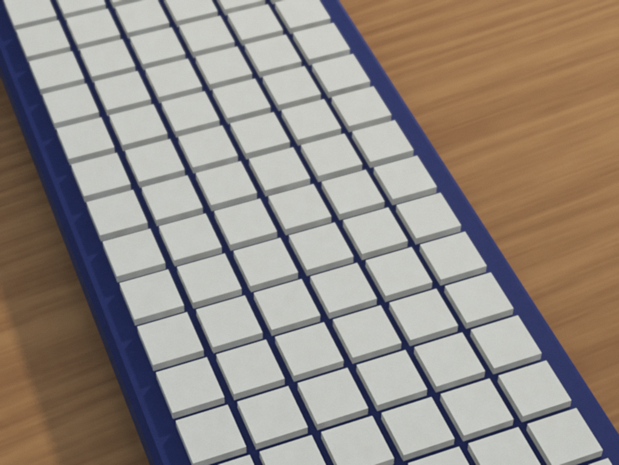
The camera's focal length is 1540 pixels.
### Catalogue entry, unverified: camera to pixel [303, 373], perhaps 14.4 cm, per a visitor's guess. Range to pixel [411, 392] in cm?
approximately 45.5 cm

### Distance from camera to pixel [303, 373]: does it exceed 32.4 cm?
yes

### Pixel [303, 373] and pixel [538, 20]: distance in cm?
approximately 20.9 cm

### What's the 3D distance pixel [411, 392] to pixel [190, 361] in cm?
approximately 6.8 cm

